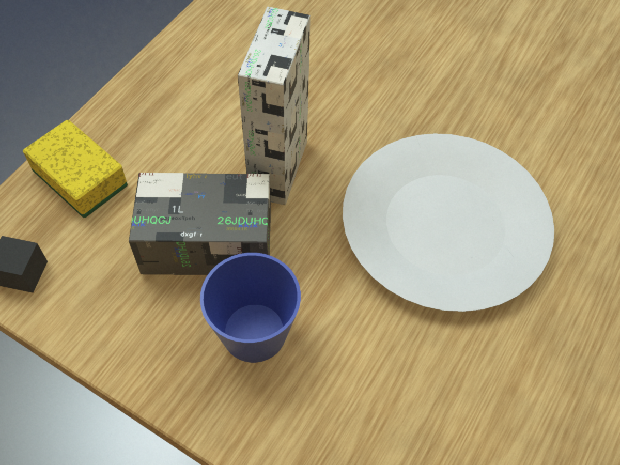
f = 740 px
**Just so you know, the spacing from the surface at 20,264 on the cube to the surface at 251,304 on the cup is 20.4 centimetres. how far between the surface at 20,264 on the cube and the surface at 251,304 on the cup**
20.4 centimetres.

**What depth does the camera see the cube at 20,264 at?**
About 64.8 centimetres.

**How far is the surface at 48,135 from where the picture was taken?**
About 72.4 centimetres.

